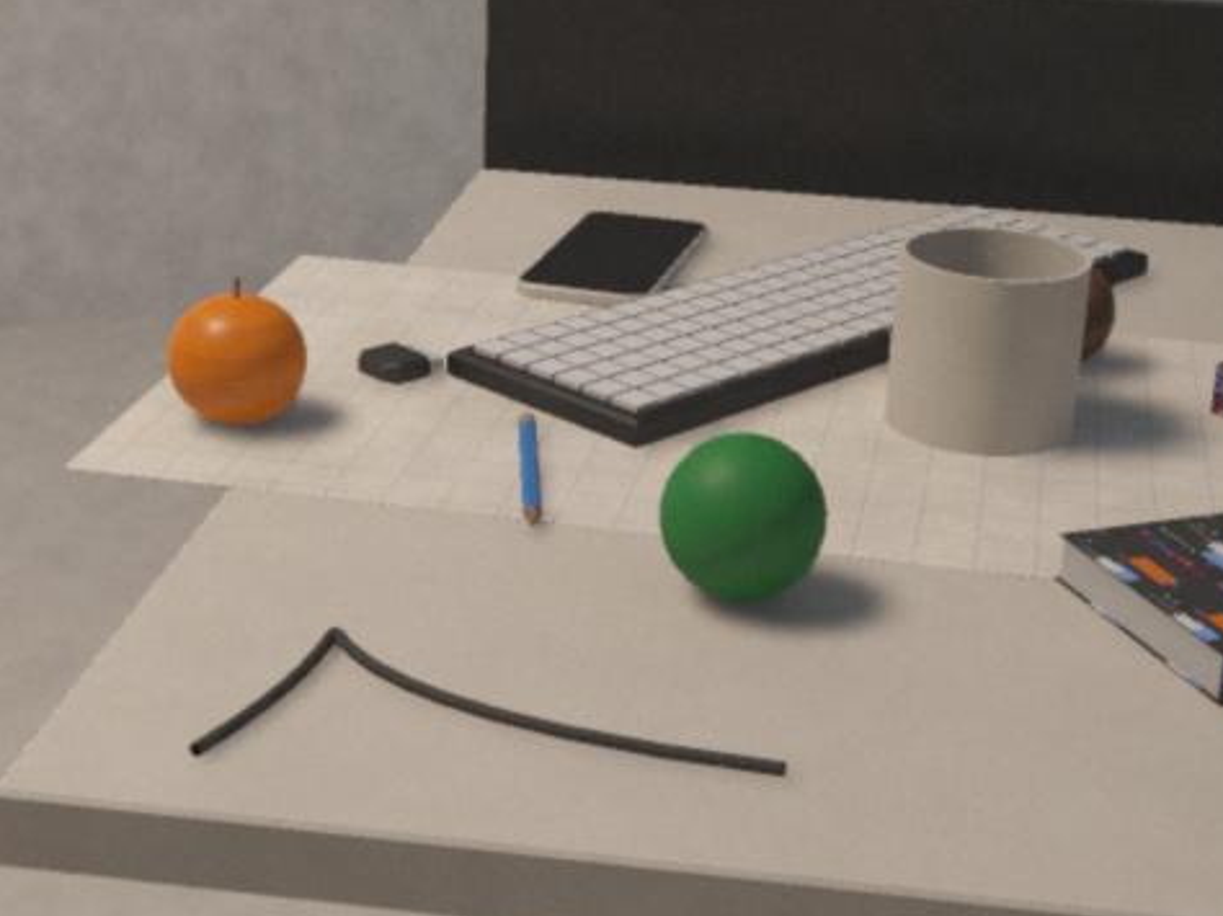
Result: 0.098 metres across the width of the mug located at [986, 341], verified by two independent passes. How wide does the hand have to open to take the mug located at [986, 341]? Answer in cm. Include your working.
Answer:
Physical size = 9.8 cm (your figure)
Answer: 9.8 cm
